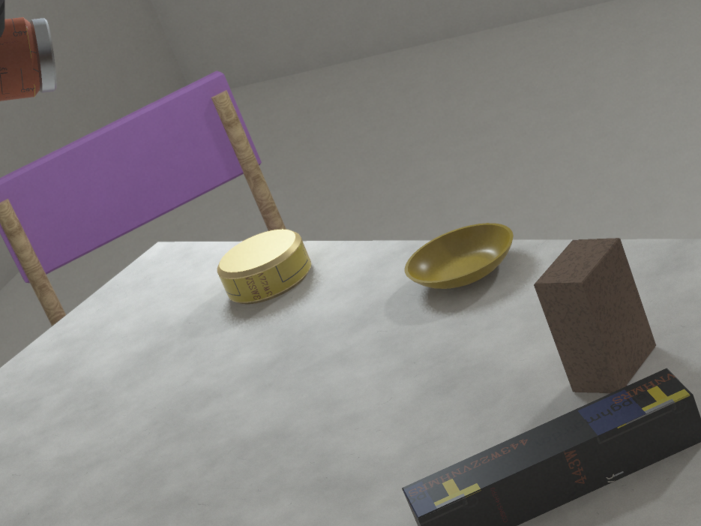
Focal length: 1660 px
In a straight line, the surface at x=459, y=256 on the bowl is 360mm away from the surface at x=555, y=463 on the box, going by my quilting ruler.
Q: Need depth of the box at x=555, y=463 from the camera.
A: 916mm.
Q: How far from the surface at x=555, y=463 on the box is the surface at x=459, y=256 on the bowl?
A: From what you told me, 360mm.
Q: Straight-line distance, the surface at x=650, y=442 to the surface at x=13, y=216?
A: 1408mm
